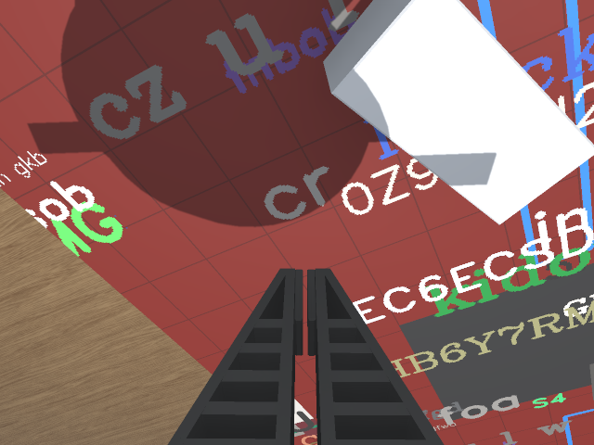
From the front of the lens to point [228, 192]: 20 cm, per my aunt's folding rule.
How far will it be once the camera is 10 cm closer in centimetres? 10 cm
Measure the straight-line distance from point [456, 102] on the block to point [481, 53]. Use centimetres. about 1.6 cm
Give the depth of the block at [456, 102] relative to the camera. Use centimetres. about 14.3 cm
